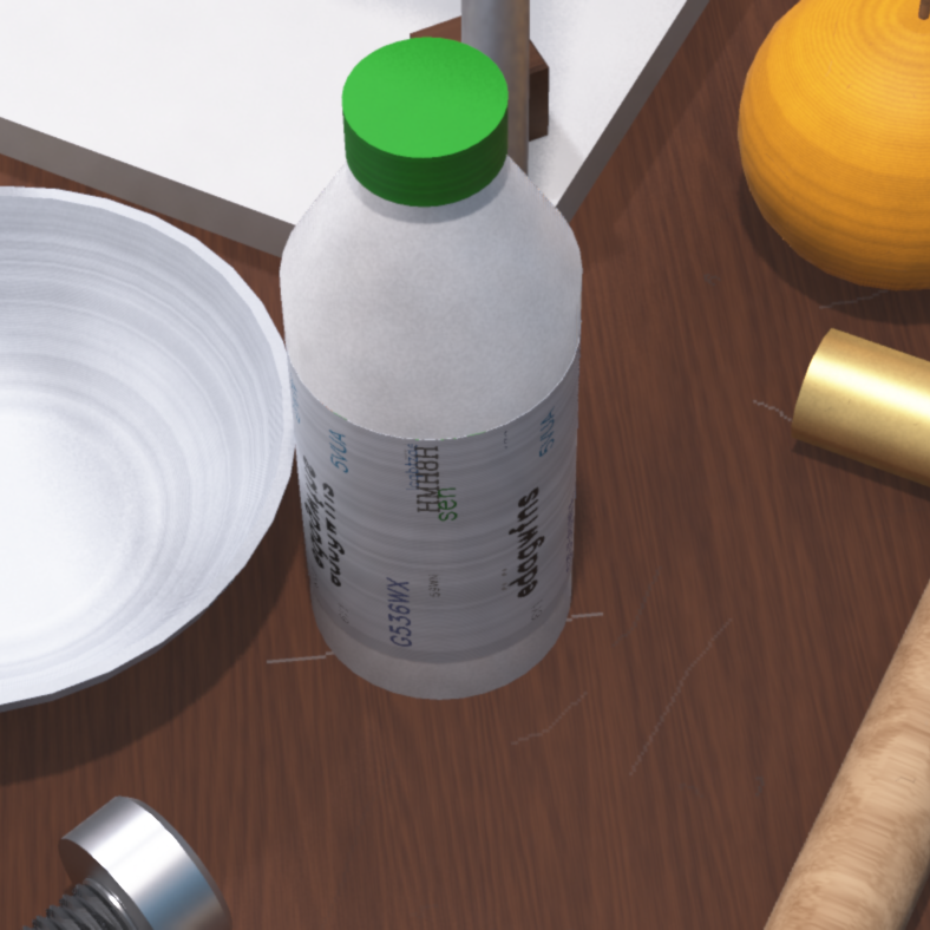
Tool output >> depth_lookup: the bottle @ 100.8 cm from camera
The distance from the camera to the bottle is 100.8 cm.
